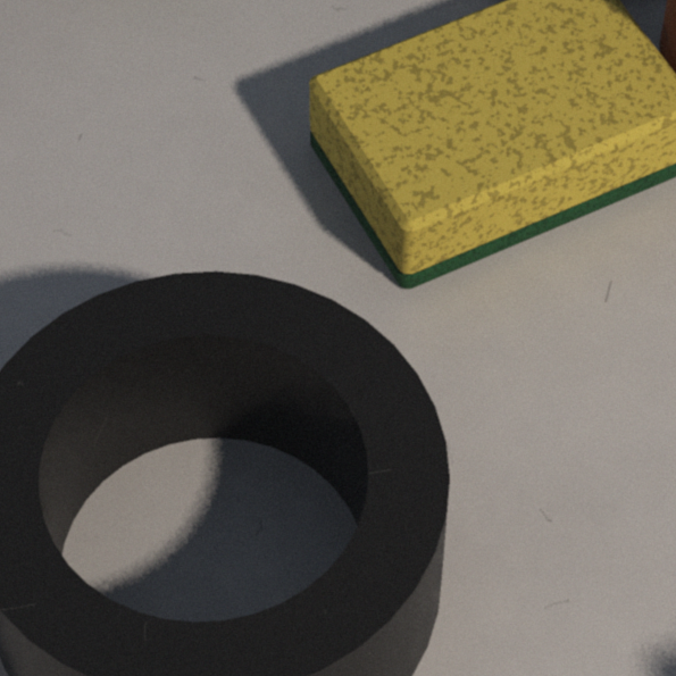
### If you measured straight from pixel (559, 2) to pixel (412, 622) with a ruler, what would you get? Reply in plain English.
Roughly 19.3 centimetres.

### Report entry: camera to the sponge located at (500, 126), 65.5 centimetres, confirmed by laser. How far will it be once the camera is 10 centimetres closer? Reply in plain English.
That would be 55.5 centimetres.

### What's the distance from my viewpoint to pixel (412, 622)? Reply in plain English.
The depth is 56.7 centimetres.

